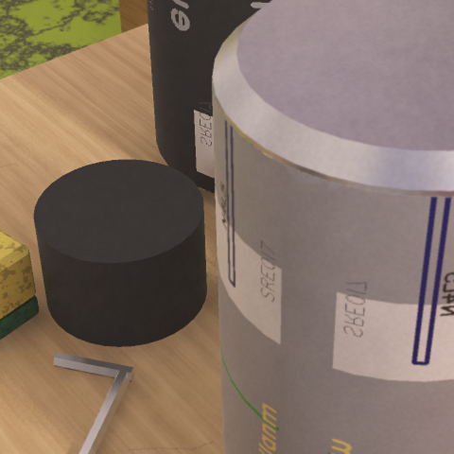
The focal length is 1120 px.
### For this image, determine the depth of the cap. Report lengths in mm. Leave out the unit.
287

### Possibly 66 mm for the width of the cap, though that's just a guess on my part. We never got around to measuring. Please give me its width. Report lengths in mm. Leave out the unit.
44

